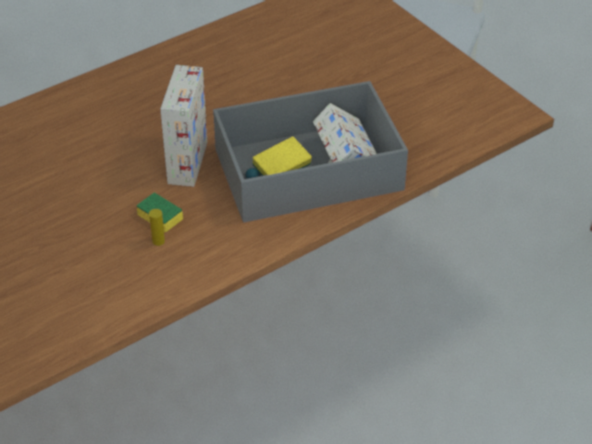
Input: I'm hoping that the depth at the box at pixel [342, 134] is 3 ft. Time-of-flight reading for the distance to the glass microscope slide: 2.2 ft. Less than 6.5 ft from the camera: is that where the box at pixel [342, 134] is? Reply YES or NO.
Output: NO.
